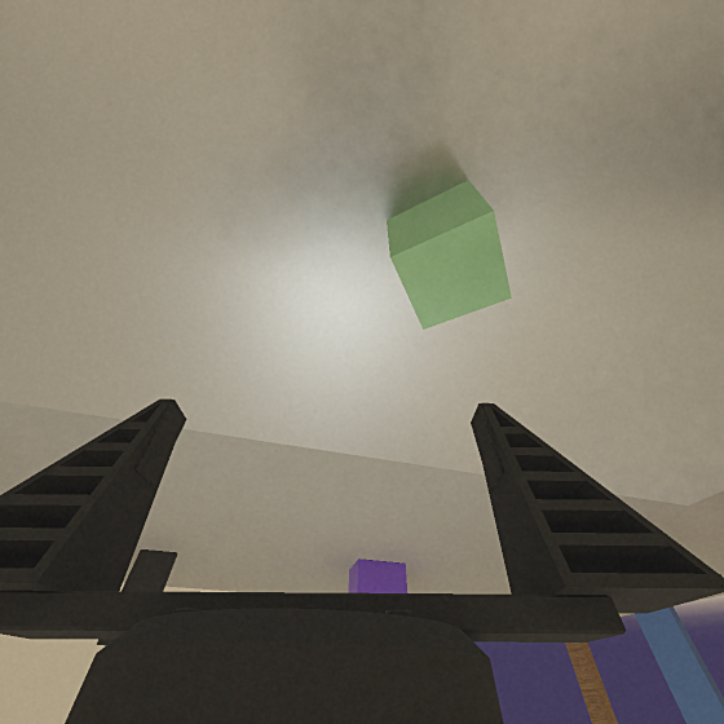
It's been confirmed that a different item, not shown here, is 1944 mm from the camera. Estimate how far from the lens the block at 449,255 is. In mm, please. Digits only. 105
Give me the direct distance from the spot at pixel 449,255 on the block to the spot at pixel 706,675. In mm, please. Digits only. 2328
